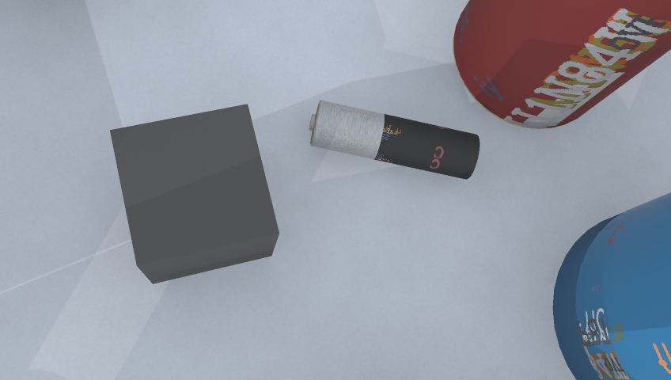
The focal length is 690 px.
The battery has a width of 1.4 centimeters.
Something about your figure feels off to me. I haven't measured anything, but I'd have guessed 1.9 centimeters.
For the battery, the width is 1.4 centimeters.
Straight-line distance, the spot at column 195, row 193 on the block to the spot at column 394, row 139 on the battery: 6.4 centimeters.
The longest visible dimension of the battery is 5.1 centimeters.
